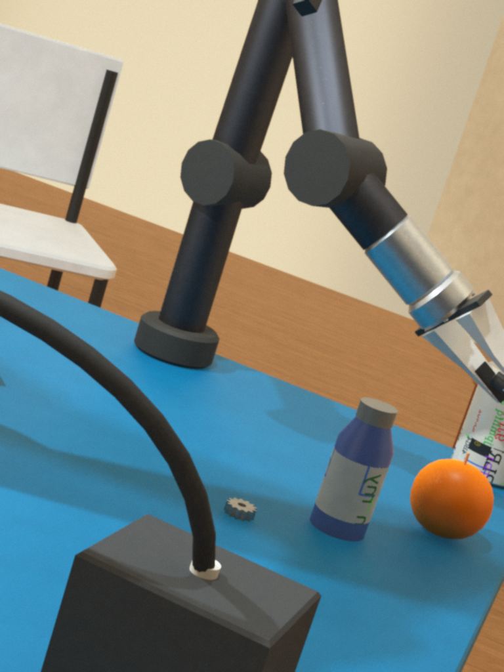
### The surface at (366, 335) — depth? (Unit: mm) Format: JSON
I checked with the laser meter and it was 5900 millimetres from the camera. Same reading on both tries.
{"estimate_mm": 5900}

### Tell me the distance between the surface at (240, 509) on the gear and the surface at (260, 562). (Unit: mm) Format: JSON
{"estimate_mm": 82}

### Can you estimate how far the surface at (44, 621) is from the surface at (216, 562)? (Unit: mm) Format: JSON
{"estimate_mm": 195}

